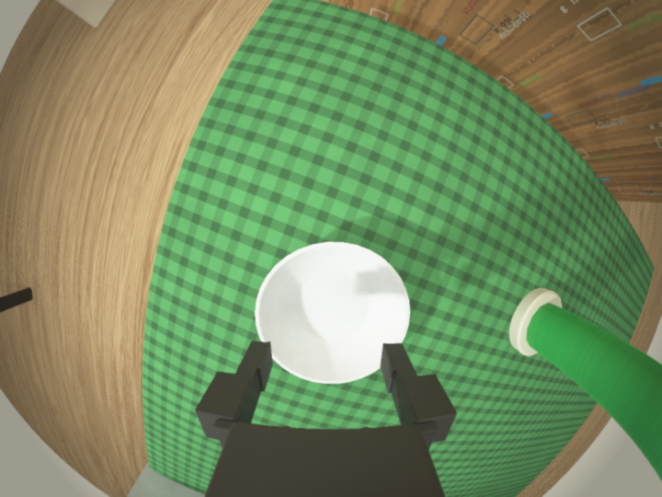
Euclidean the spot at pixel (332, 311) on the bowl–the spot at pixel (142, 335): 126.1 centimeters
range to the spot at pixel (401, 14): 34.1 centimeters
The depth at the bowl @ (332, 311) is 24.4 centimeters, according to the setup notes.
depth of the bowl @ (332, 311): 24.4 centimeters
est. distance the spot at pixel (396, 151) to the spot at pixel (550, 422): 60 centimeters
